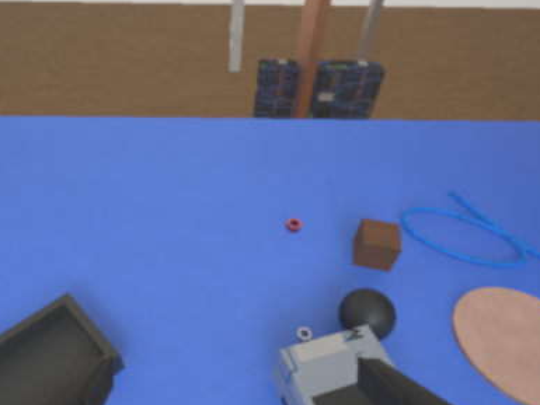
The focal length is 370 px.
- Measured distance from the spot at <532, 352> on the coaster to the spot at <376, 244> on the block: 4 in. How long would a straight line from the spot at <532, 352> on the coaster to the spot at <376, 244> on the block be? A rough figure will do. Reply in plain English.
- The distance from the spot at <532, 352> on the coaster to the spot at <376, 244> on the block is 4 in.
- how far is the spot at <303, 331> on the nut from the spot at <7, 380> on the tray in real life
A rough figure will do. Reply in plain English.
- The 3D distance between the spot at <7, 380> on the tray and the spot at <303, 331> on the nut comes to 7 in.
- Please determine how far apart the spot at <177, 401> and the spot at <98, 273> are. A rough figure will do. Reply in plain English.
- Taking depth into account, the spot at <177, 401> and the spot at <98, 273> are 4 in apart.
